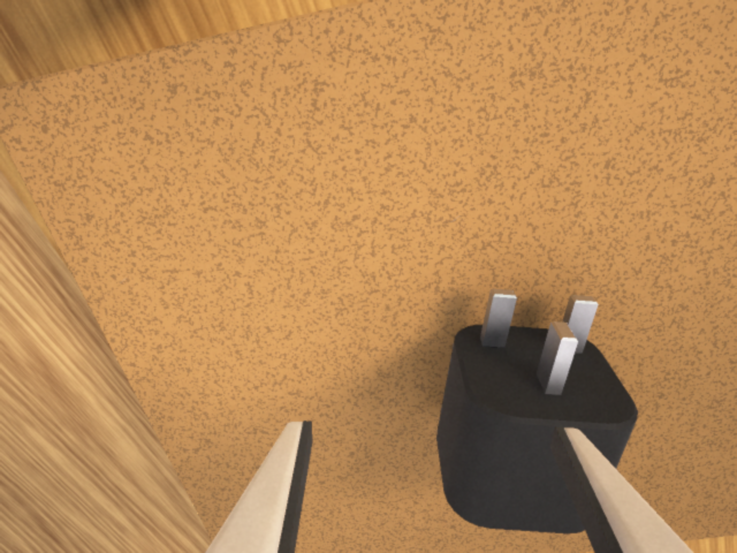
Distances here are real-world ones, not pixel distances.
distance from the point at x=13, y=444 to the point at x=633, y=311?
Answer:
Roughly 25 centimeters
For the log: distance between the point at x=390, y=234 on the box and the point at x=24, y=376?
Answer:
Roughly 16 centimeters
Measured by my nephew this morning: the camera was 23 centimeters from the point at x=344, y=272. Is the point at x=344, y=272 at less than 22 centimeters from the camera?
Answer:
Nope
